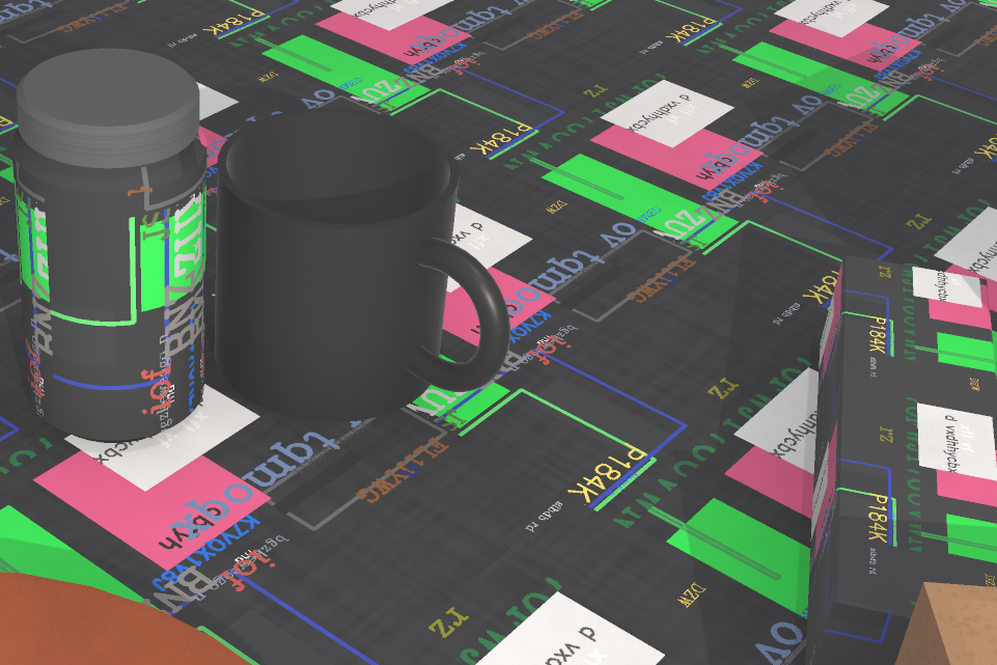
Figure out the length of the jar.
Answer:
12.9 cm
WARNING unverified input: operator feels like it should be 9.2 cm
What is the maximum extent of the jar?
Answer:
12.9 cm
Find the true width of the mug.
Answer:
9.3 cm
